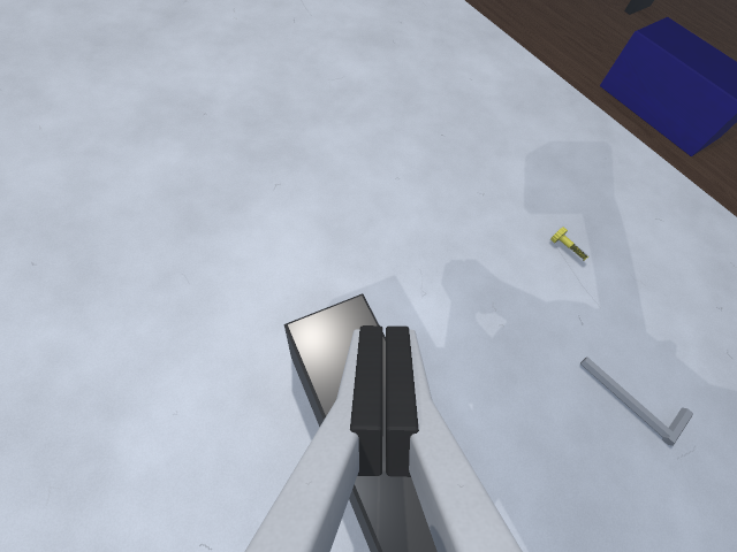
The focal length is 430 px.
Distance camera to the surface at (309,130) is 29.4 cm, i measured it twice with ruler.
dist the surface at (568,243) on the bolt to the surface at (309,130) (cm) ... 18.4
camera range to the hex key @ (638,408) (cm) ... 21.5
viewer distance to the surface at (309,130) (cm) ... 29.4
